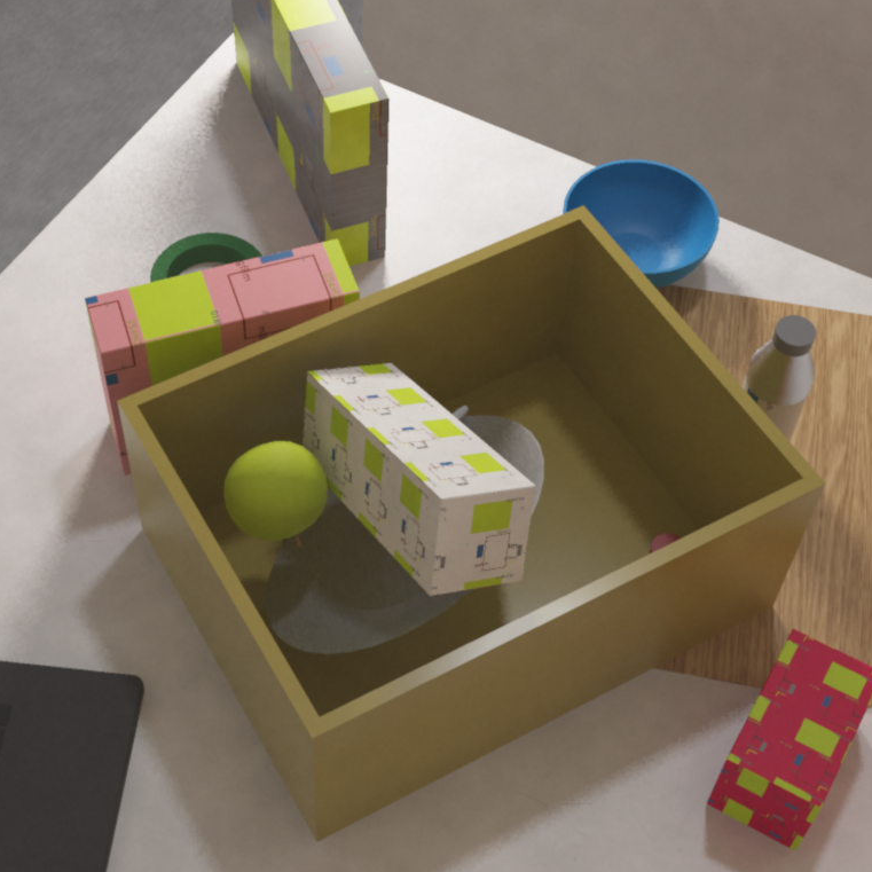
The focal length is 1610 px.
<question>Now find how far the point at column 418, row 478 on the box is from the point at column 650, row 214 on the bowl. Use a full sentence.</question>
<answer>Going straight from the point at column 650, row 214 on the bowl to the point at column 418, row 478 on the box covers 54.2 cm.</answer>
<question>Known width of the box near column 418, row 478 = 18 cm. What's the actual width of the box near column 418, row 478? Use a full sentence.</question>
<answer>The width of the box near column 418, row 478 is 18 cm.</answer>
